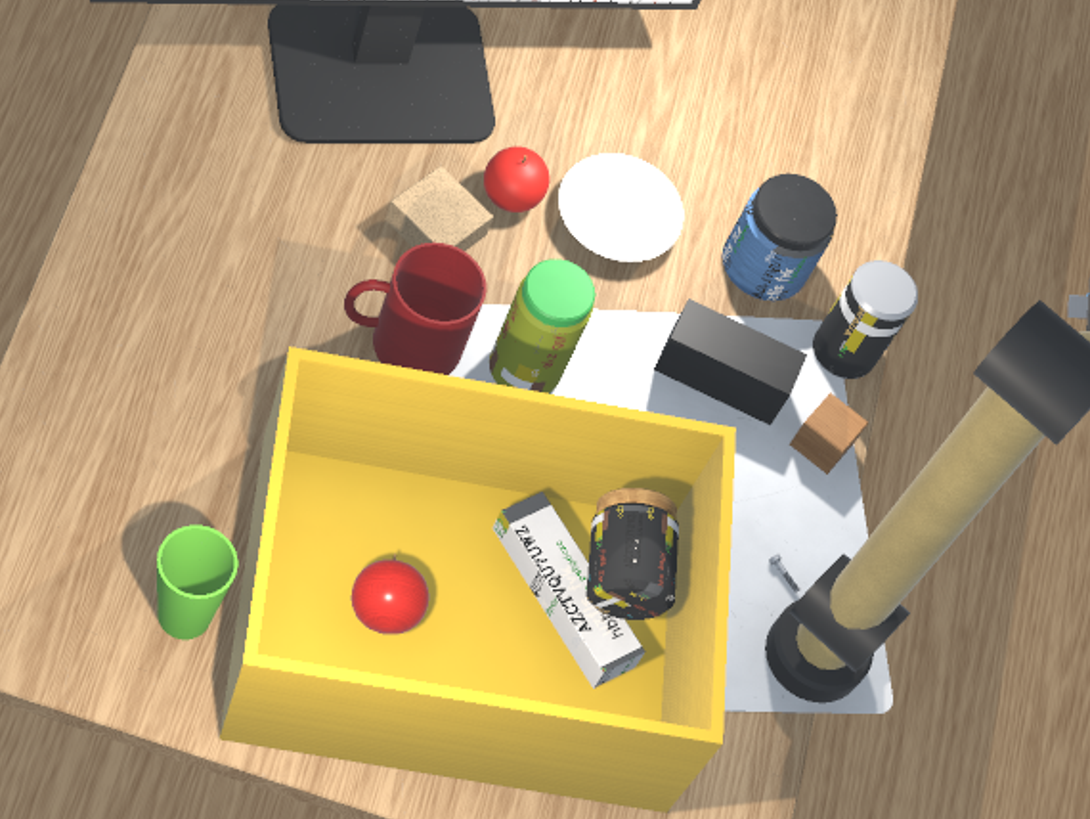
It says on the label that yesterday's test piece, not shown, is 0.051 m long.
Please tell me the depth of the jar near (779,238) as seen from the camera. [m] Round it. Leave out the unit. 2.3
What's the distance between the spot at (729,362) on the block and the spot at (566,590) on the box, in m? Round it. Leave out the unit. 0.3
